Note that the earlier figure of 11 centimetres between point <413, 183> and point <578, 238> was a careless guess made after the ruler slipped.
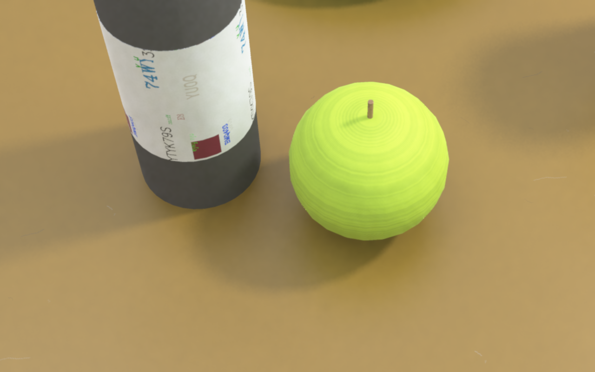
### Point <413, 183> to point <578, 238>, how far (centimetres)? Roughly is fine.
I get 10 centimetres.

